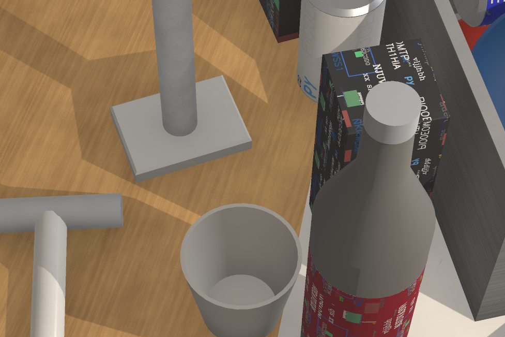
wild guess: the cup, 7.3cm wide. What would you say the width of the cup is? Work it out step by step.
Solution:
Distance from the camera: about 85.4 cm
Edge pixels: (181, 246), (289, 294)
Size in the image = sqrt((289 - 181)^2 + (294 - 246)^2) = 118 px
Focal length: about 1230 px
Actual size = distance from the camera * size in the image / focal length = 85.4 * 118 / 1230 = 8.2 cm
